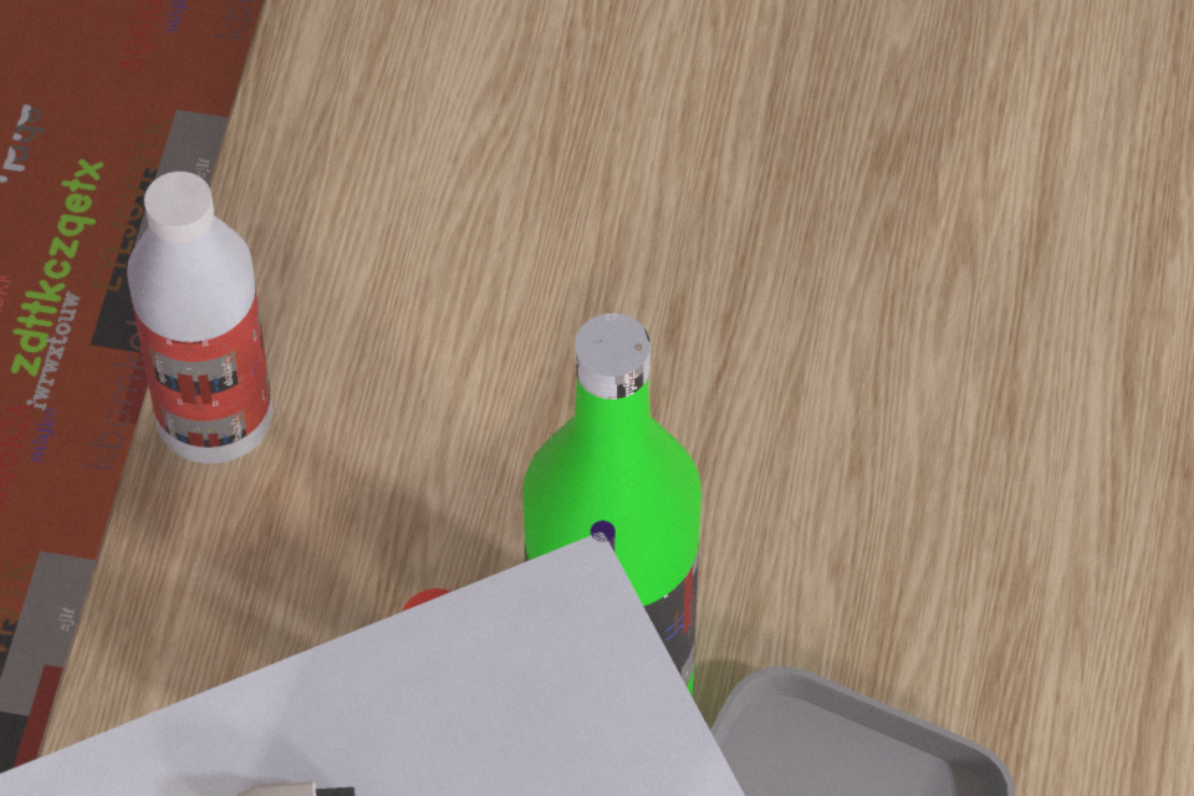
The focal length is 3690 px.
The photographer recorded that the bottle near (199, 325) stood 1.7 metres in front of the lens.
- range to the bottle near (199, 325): 1.7 metres
